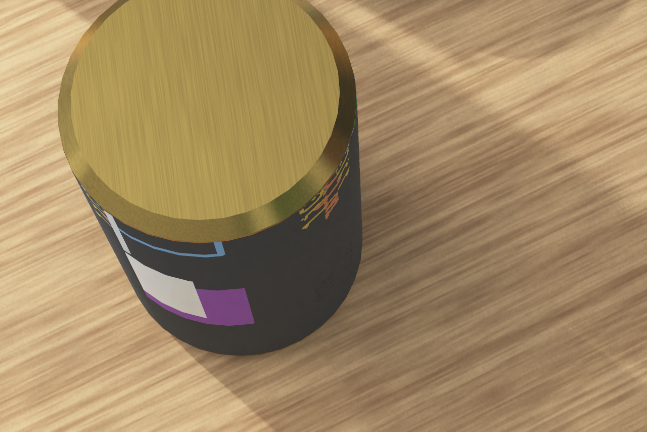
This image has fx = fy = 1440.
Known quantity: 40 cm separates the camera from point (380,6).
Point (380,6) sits 40 cm from the camera.
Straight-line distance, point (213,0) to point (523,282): 12 cm.
